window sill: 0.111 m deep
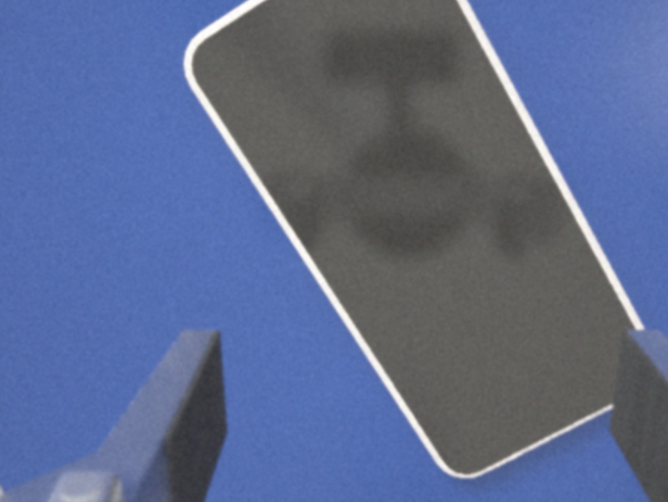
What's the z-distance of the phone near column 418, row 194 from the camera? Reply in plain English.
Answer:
The depth is 0.177 m.
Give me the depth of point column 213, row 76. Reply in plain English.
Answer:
It's roughly 0.173 m from the lens.
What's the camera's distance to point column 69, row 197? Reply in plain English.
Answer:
0.194 m.
